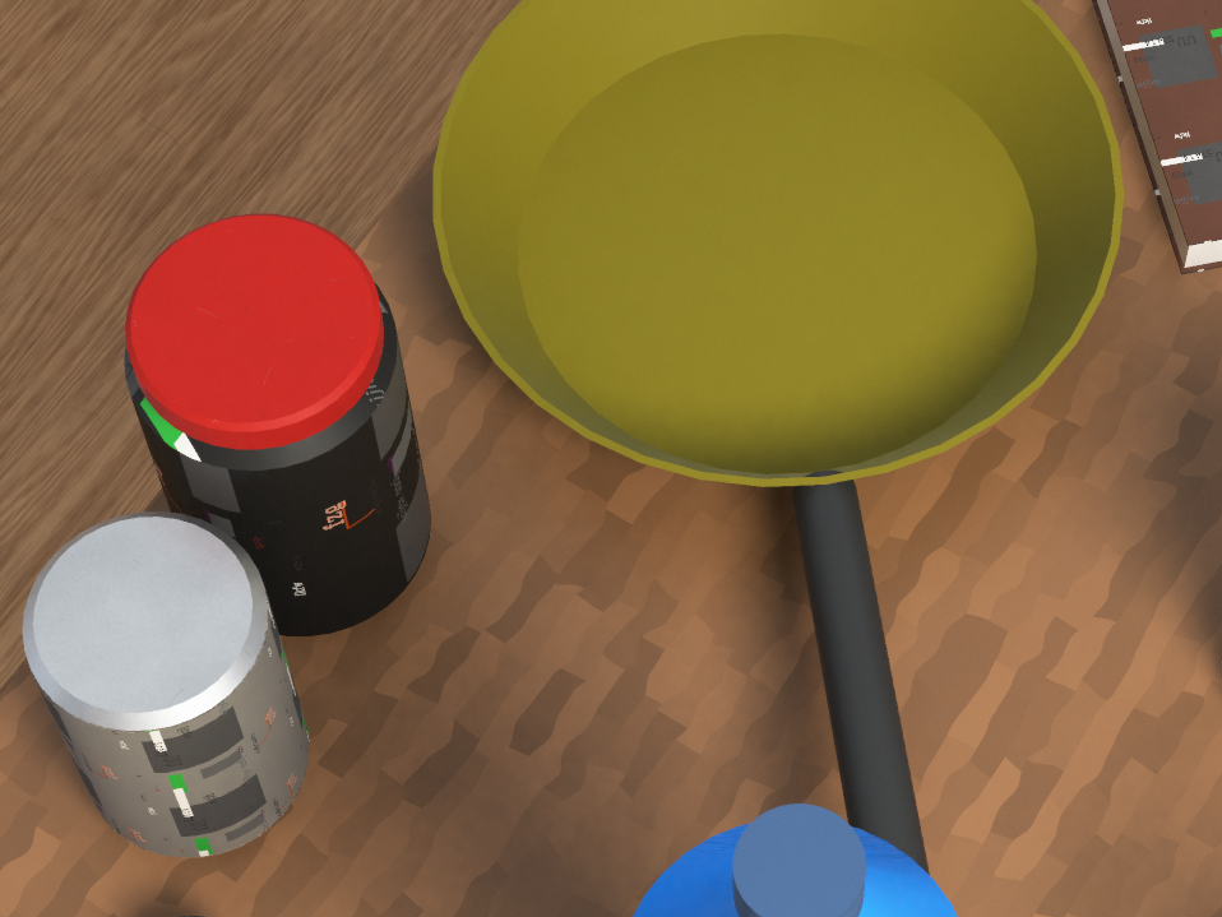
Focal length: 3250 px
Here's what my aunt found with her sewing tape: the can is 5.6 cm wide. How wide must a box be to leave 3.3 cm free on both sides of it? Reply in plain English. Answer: Going by the figure you gave, it's 12.2 cm.
